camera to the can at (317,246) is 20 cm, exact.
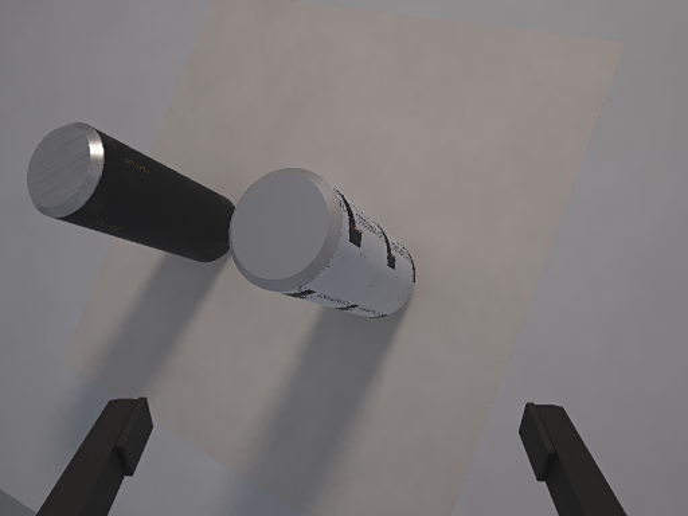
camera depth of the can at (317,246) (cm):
20
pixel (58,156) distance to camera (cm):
26.7
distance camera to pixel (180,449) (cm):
36.2
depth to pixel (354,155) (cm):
35.7
